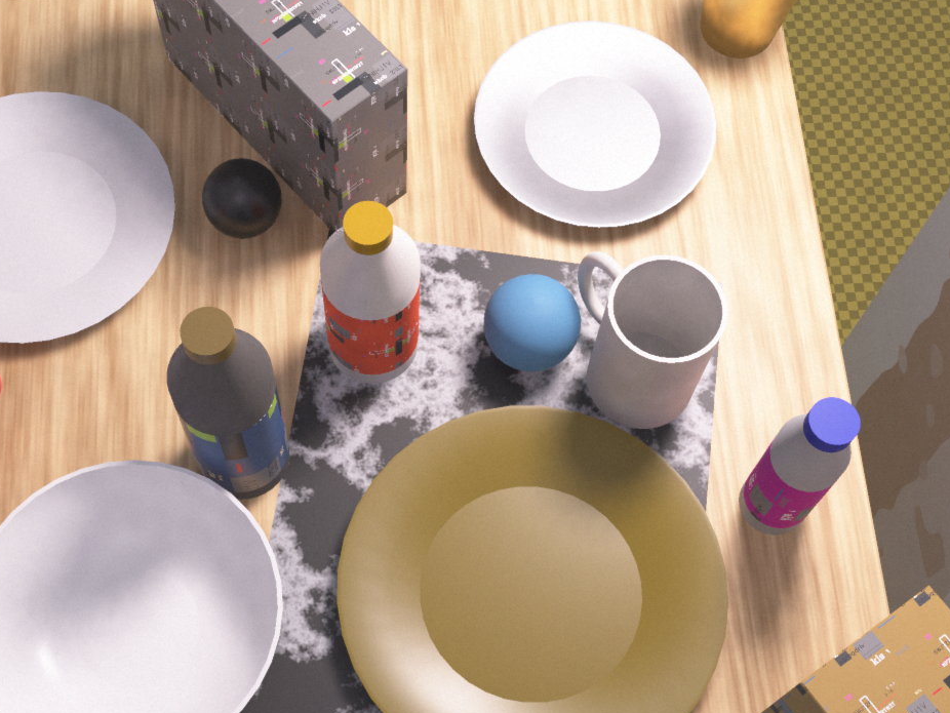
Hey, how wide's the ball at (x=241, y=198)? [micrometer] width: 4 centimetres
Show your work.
True size ≈ 4.0 cm, as given
Answer: 4.0 cm
